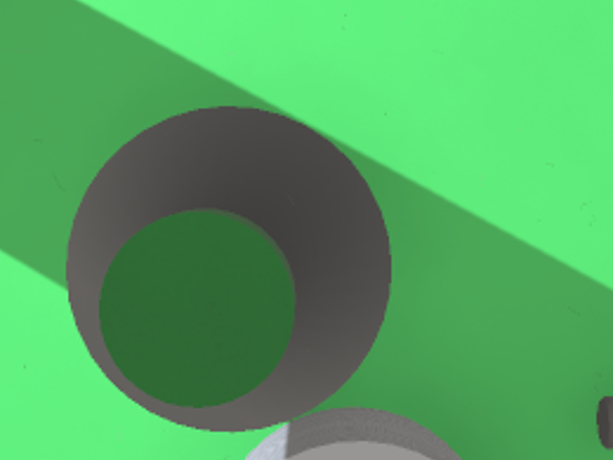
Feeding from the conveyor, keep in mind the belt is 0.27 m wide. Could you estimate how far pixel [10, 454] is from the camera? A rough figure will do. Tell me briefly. The z-distance from the camera to pixel [10, 454] is 0.39 m.
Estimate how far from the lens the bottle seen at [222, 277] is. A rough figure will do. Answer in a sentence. In camera coordinates, the bottle seen at [222, 277] has a depth of 0.17 m.
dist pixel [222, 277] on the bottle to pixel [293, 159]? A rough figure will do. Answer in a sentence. The distance from pixel [222, 277] on the bottle to pixel [293, 159] is 0.06 m.
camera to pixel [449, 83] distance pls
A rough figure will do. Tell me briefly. In camera coordinates, pixel [449, 83] has a depth of 0.38 m.
